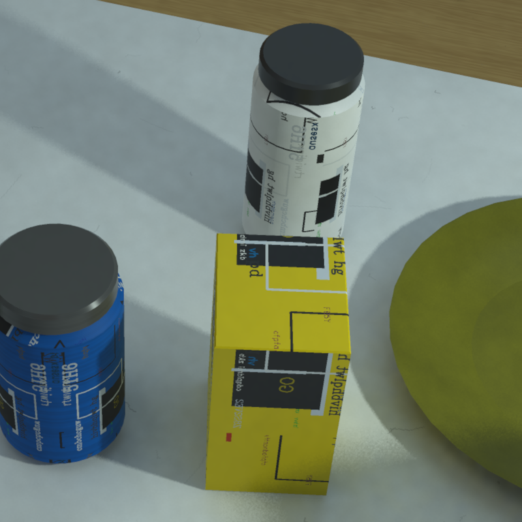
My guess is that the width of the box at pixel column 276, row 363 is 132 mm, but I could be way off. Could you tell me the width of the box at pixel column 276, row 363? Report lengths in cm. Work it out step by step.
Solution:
Depth ≈ 69.6 cm
Edges: (208, 360), (348, 367)
Size in pixels = √((348 - 208)² + (367 - 360)²) = 140 px
Focal length ≈ 1440 px
Real size = depth · size in pixels / focal length = 69.6 · 140 / 1440 = 6.8 cm
